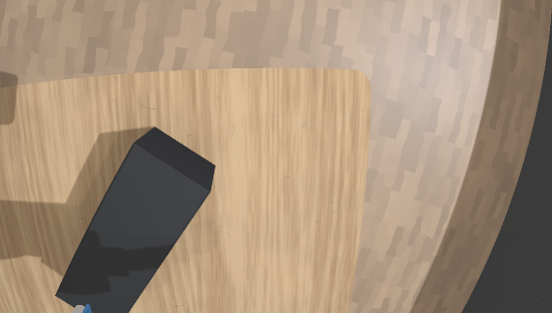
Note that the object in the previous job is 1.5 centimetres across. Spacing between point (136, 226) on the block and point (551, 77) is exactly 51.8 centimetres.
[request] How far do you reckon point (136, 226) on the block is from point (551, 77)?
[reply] 51.8 centimetres
